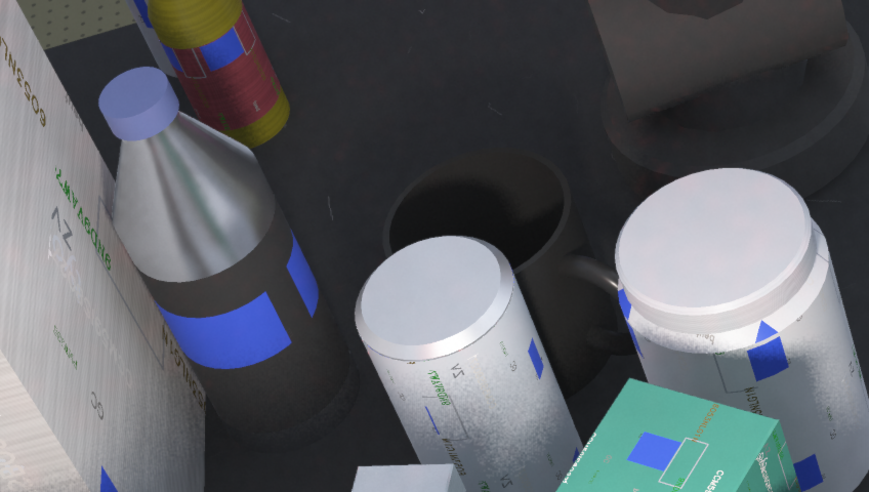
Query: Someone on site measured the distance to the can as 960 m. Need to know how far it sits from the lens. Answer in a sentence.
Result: That 960 m doesn't fit this picture. I'd estimate 962mm.
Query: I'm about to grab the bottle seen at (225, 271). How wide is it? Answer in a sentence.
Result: It's about 65mm across.
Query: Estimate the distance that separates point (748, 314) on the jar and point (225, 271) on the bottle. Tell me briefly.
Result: Estimated: 236mm.
